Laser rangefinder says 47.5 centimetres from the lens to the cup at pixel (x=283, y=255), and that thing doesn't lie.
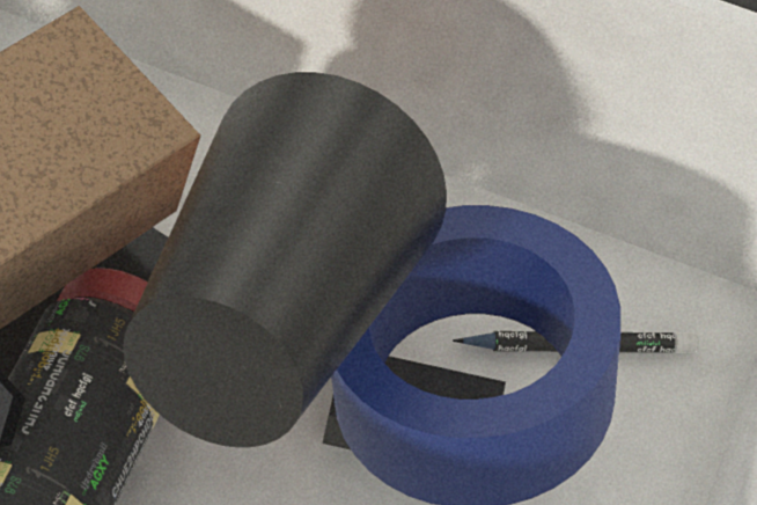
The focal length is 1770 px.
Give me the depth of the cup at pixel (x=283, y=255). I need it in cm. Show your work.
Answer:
Depth = 47.5 cm (as stated)
No estimate is needed, so the answer is 47.5 cm.
